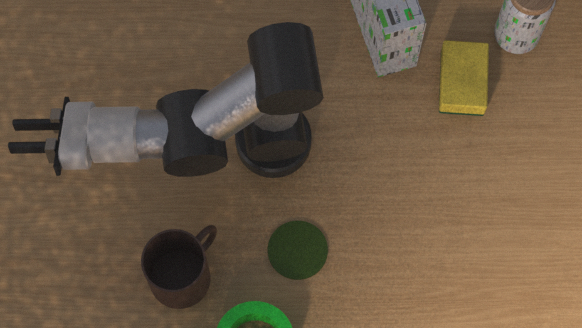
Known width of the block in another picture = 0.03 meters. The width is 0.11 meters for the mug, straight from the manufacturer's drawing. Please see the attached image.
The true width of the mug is 0.11 meters.
